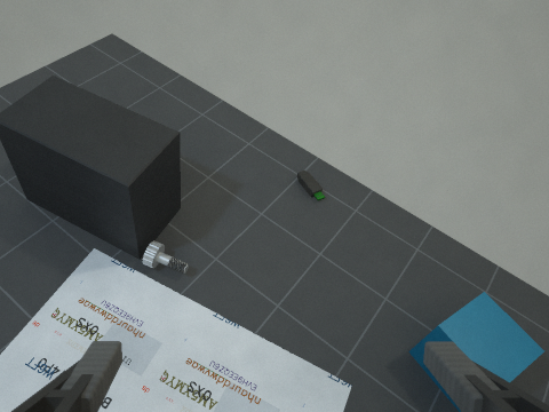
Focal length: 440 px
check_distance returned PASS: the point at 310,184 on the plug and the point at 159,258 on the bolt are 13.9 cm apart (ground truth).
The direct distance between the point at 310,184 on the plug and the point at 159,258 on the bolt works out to 13.9 cm.
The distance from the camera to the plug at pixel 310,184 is 36.7 cm.
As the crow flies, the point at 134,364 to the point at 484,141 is 159.9 cm.
